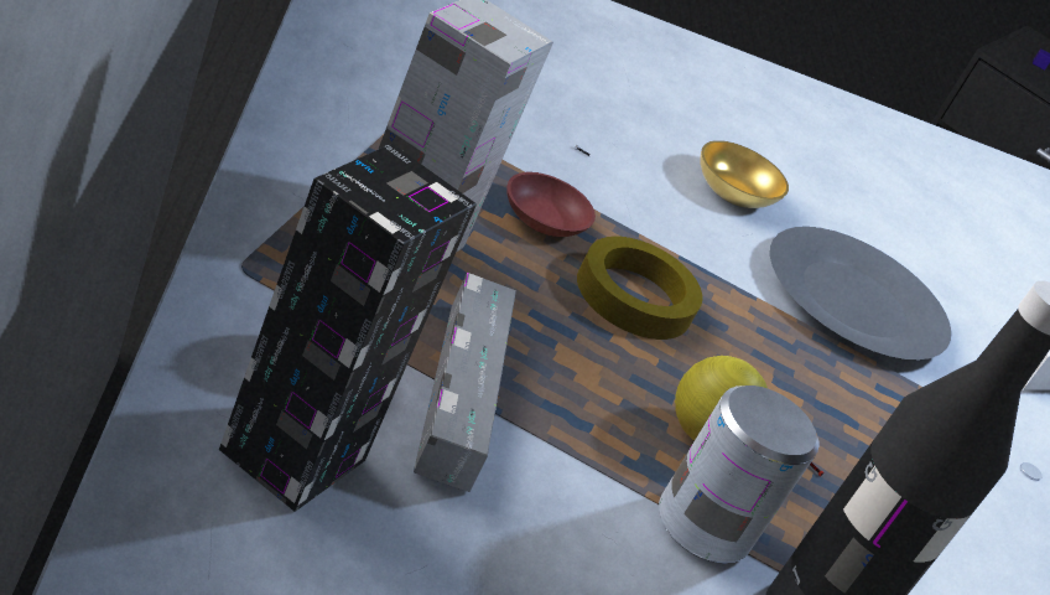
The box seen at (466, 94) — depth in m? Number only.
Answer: 1.069
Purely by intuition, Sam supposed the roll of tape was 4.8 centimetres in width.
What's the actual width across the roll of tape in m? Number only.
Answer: 0.103
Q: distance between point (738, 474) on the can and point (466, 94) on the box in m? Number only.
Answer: 0.34
